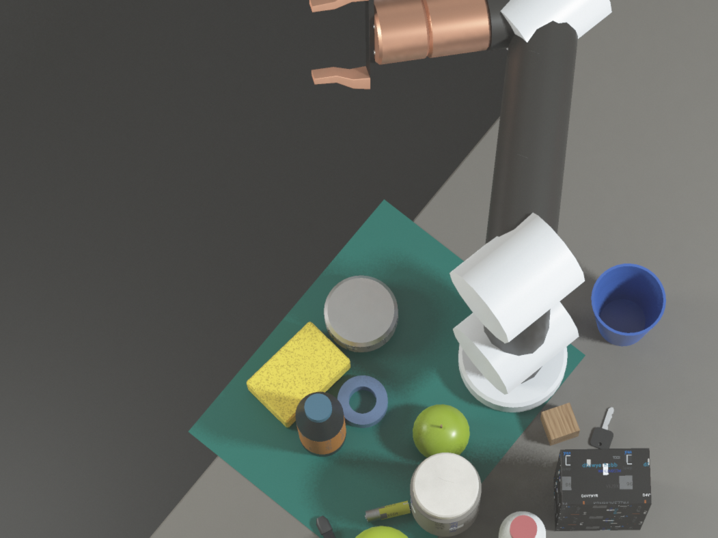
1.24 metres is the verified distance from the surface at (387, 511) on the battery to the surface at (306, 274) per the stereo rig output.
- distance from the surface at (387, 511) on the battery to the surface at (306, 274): 1.24 metres.
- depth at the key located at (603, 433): 3.96 metres.
